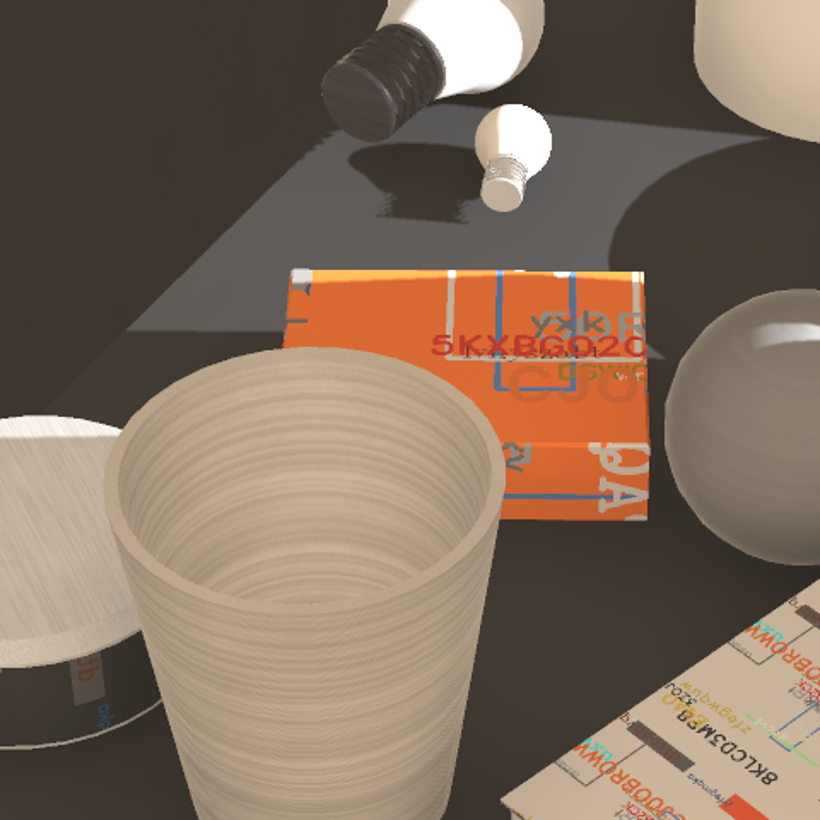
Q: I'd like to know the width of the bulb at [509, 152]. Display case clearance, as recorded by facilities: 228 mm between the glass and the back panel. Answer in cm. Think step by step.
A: Depth: about 88.0 cm
Edges: (479, 158), (547, 158)
Size in the image = 547 - 479 = 68 px
Focal length: about 3140 px
Actual size = depth * size in the image / focal length = 88.0 * 68 / 3140 = 1.9 cm
